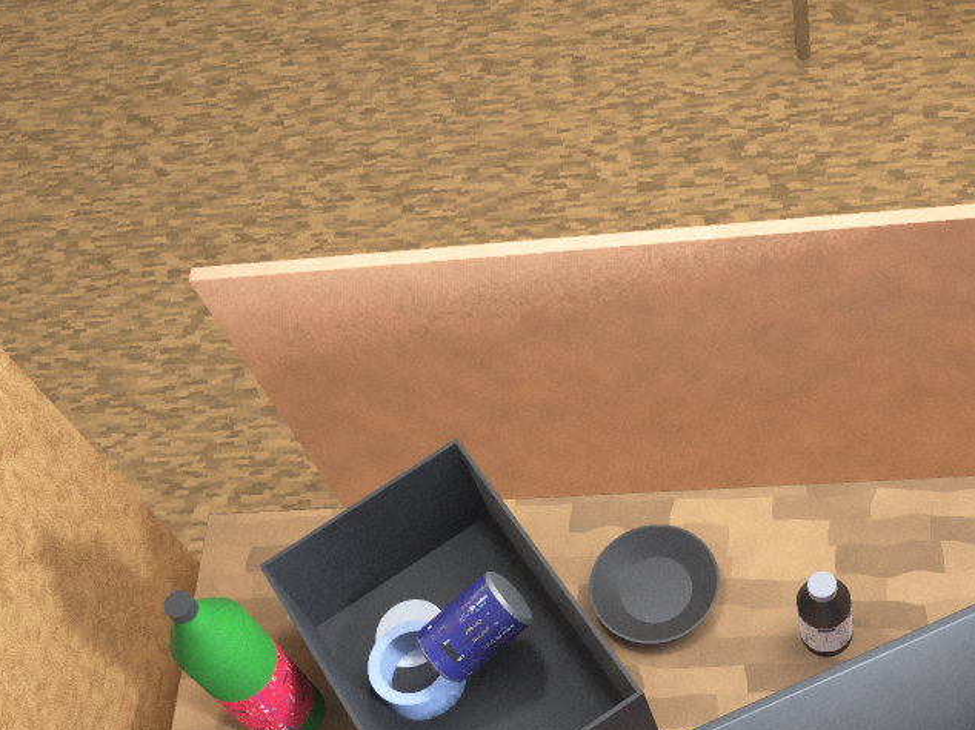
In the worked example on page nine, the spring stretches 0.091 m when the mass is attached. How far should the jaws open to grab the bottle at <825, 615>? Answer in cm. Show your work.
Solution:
Distance from the camera ≈ 158.9 cm
Edges: (798, 618), (851, 610)
Size in the image = √((851 - 798)² + (618 - 610)²) = 54 px
Focal length ≈ 1500 px
Physical size = distance from the camera × size in the image / focal length = 158.9 × 54 / 1500 = 5.7 cm
